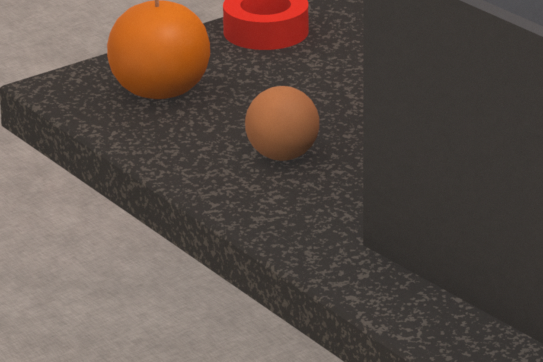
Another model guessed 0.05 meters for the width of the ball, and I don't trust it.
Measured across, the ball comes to 0.04 meters.
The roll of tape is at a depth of 1.77 meters.
